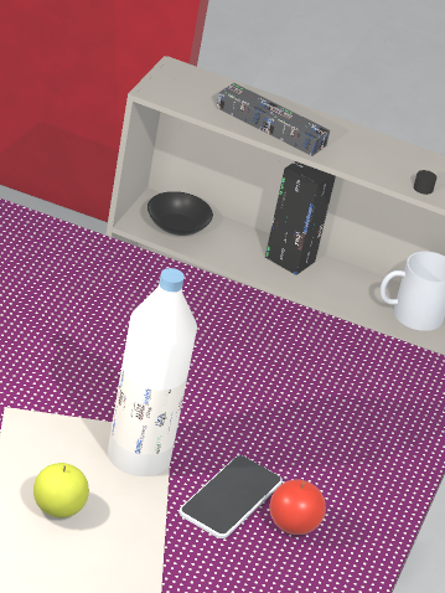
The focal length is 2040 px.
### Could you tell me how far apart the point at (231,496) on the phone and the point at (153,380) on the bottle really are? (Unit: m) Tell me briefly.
Roughly 0.21 m.

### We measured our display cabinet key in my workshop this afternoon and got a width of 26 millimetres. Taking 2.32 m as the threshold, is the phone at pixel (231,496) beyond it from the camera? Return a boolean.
True

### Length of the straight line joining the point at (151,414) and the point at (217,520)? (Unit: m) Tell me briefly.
Around 0.17 m, point to point.

